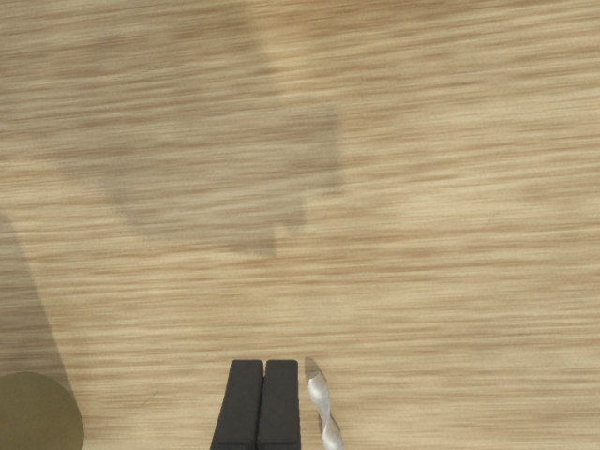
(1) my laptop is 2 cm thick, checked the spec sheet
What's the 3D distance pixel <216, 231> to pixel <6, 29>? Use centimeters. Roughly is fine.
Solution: 12 cm
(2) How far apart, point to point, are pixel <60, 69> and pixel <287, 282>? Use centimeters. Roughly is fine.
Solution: 12 cm
